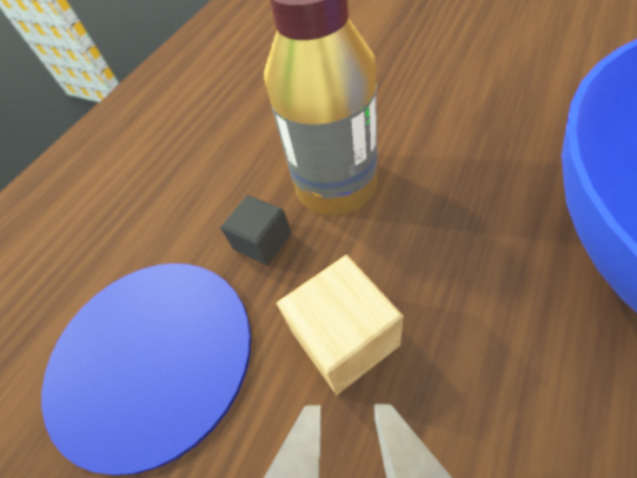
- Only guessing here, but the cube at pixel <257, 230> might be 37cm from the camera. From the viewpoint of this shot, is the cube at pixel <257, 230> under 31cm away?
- yes
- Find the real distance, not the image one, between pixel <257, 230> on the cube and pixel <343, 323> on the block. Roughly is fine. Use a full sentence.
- Between pixel <257, 230> on the cube and pixel <343, 323> on the block, the distance is 7cm.
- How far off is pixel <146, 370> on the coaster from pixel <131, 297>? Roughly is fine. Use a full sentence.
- The direct distance between pixel <146, 370> on the coaster and pixel <131, 297> works out to 4cm.
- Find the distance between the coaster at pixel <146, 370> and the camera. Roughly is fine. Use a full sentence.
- Seen from the camera, the coaster at pixel <146, 370> lies at a depth of 18cm.
